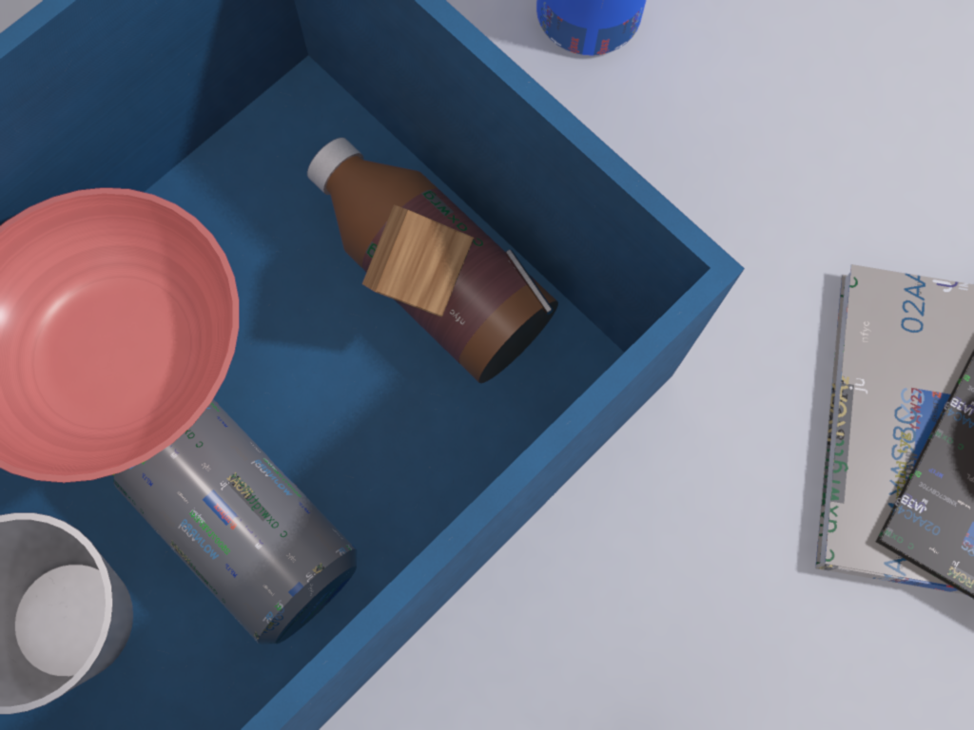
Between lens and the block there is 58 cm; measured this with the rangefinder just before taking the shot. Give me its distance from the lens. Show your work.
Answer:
Depth ~ 58.0 cm (as stated)
Answer: 58.0 cm
